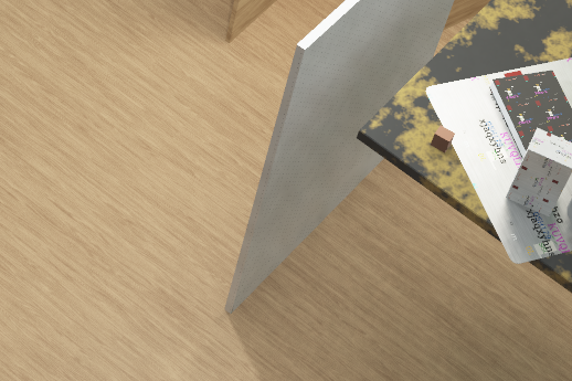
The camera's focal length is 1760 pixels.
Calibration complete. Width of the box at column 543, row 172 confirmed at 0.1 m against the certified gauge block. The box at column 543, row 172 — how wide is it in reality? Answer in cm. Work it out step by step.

True size = 10.0 cm (as stated)
No estimate is needed, so the answer is 10.0 cm.
